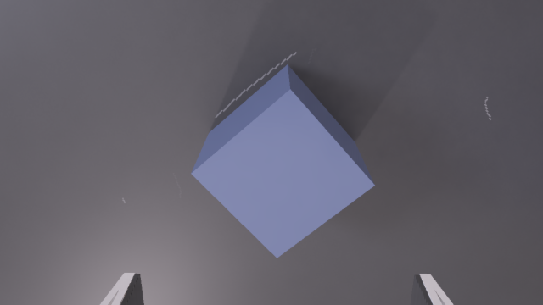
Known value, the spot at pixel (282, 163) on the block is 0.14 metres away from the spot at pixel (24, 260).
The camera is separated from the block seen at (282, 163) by 0.15 metres.
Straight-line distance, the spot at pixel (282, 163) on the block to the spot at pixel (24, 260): 0.14 metres.
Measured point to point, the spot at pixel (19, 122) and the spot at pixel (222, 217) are 0.09 metres apart.
